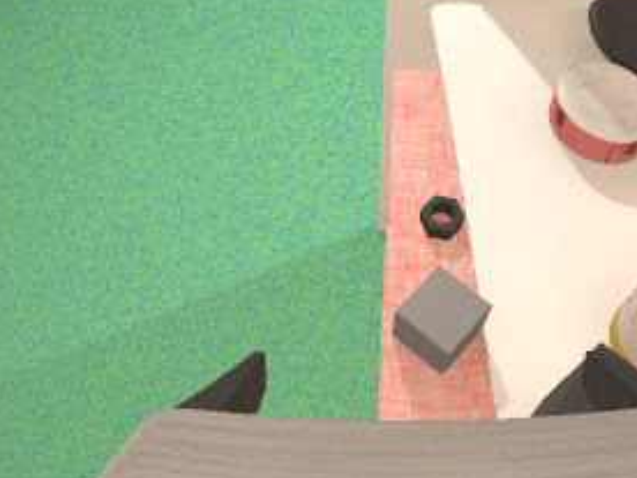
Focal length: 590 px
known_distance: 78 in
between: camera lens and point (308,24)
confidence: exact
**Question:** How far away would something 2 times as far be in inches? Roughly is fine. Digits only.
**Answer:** 156

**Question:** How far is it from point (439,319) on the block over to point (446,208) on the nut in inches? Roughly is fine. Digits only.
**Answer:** 5

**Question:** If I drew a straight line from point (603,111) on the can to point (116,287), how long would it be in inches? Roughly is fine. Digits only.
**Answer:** 52

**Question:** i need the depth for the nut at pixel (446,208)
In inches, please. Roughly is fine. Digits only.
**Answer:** 19

